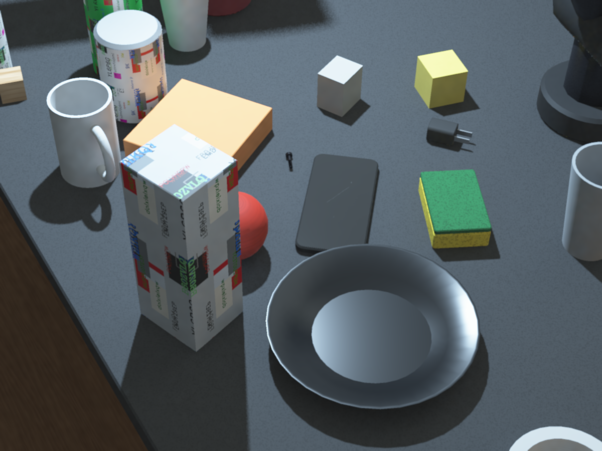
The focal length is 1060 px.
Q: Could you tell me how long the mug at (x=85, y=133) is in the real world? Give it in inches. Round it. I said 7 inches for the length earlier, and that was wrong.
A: 5
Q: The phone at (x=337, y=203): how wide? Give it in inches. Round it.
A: 3
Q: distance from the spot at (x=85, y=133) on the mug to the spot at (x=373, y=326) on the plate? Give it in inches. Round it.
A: 14
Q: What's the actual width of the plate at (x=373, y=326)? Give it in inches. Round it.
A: 8
